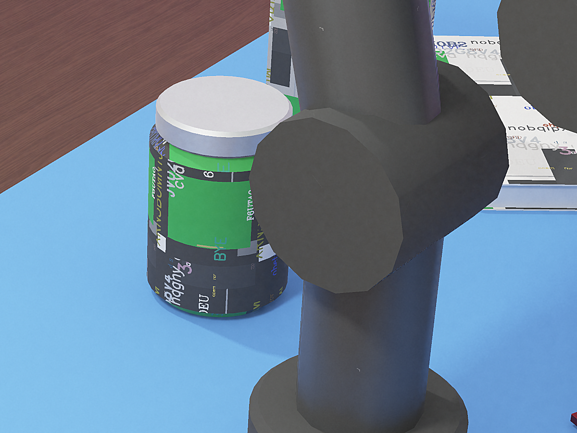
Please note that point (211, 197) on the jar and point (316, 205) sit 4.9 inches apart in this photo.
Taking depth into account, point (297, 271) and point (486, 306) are 6.7 inches apart.
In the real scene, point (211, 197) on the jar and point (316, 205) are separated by 4.9 inches, point to point.
